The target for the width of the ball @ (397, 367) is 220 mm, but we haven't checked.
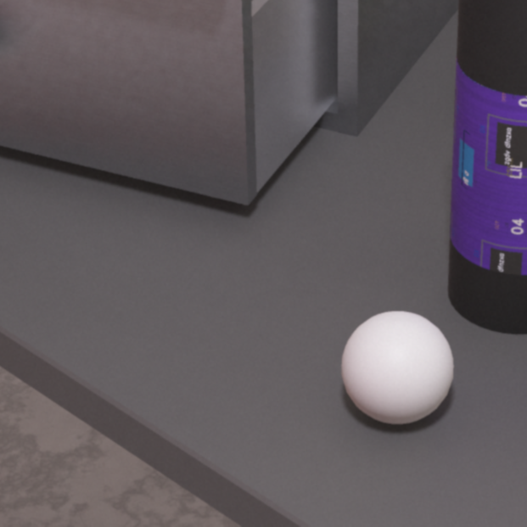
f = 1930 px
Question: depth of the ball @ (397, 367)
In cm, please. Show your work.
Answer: Physical size ≈ 5.5 cm
Edge pixels: (342, 367), (452, 367)
Size in pixels = 452 - 342 = 110 px
Distance = focal length × physical size / size in pixels = 1930 × 5.5 / 110 = 96.5 cm
